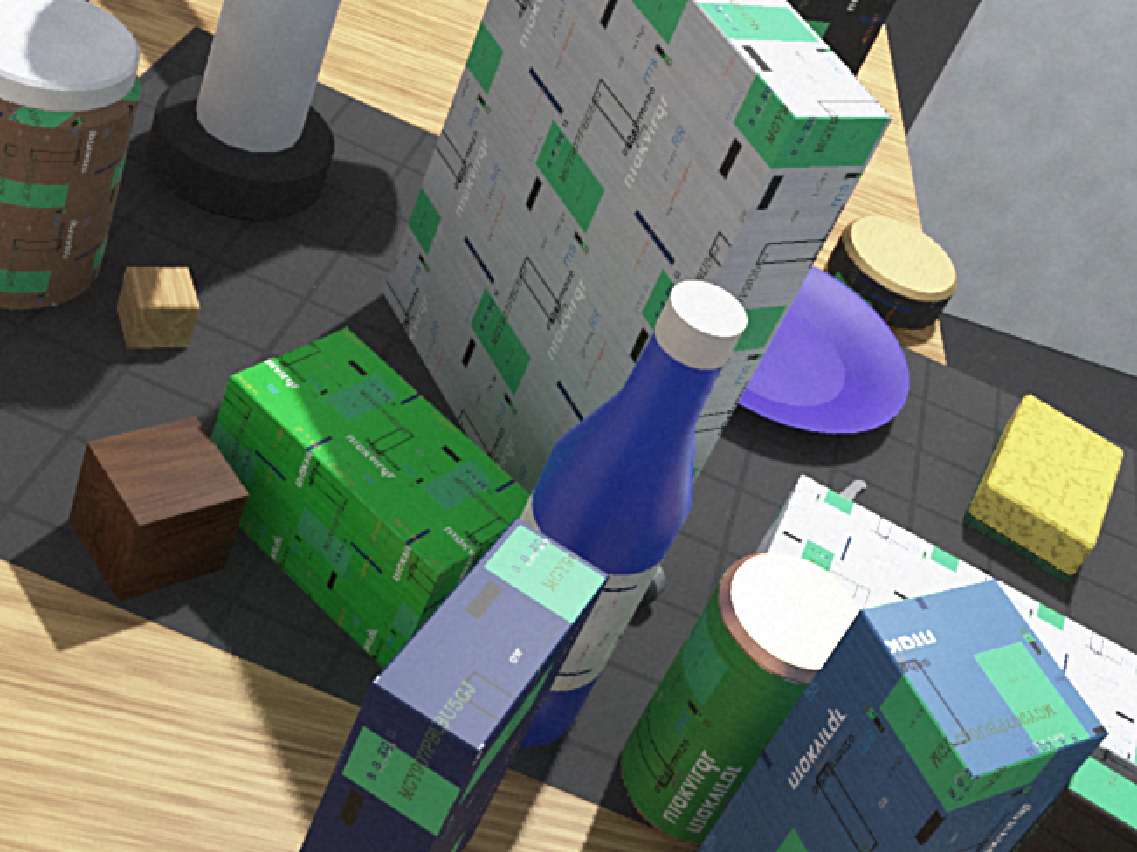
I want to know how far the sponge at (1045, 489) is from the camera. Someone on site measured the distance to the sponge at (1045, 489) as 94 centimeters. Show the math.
Distance from the camera ≈ 94.0 cm (given)
So the depth is 94.0 cm.
